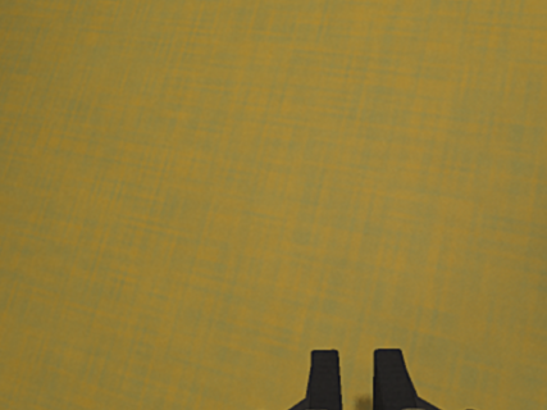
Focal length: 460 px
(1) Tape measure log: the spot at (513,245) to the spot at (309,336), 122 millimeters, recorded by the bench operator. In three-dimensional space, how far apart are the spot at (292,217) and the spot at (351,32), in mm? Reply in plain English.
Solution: It comes to 126 millimeters.
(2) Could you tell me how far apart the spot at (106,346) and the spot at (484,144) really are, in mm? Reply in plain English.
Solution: Straight line: 258 millimeters.
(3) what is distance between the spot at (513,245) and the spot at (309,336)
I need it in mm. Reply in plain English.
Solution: I get 122 millimeters.
